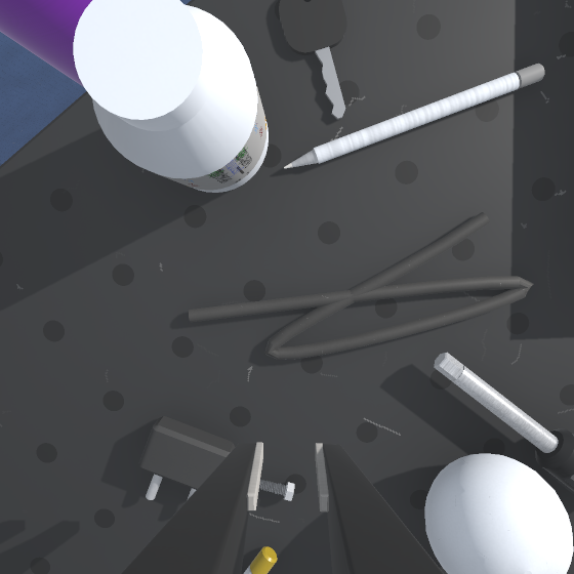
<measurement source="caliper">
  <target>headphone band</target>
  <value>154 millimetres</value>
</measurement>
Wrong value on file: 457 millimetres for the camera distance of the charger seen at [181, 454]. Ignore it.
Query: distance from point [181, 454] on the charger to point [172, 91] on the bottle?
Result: Straight line: 160 millimetres.
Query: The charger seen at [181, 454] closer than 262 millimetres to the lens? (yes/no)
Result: Yes.
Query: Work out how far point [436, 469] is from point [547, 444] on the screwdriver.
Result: roughly 51 millimetres
